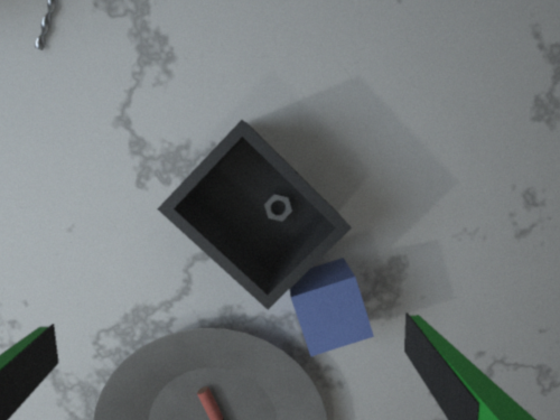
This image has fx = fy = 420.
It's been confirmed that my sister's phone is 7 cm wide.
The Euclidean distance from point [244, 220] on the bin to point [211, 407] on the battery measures 16 cm.
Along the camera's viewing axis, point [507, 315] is 36 cm out.
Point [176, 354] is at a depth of 35 cm.
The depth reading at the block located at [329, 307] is 31 cm.
